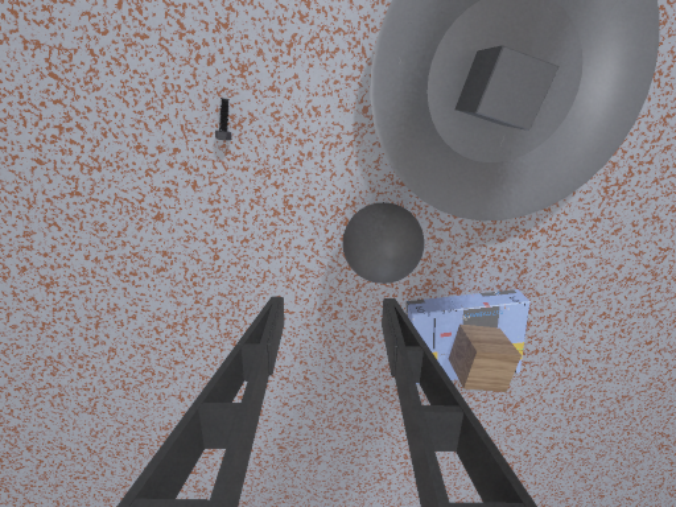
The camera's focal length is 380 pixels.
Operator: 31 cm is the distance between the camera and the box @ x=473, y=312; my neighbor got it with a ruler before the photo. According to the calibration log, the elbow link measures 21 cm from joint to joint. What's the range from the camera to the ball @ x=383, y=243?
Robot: Approximately 24.3 cm.
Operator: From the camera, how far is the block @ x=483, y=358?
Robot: Approximately 28.4 cm.
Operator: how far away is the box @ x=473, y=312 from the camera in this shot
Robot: 31 cm.
